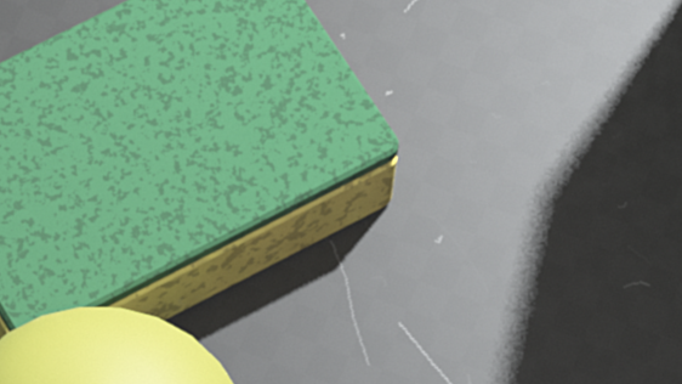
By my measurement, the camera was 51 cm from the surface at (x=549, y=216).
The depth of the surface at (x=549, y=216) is 51 cm.
